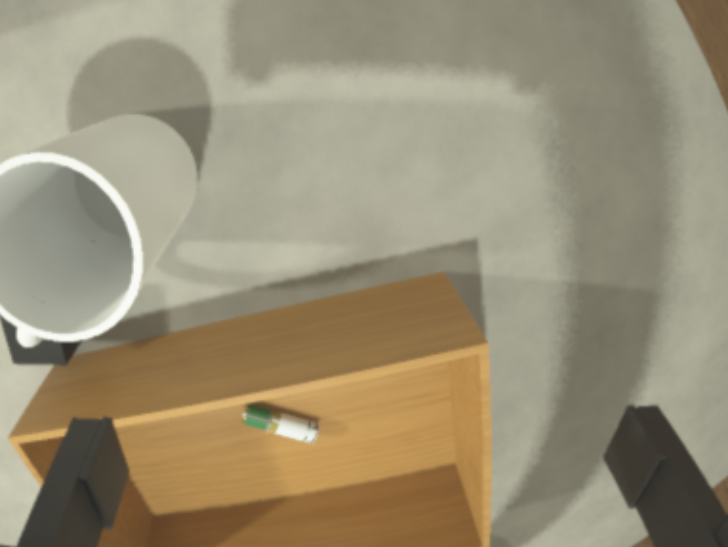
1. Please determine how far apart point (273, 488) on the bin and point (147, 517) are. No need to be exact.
approx 11 cm
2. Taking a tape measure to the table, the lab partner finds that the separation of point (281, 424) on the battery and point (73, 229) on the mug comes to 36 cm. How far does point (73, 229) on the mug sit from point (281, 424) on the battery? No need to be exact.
36 cm
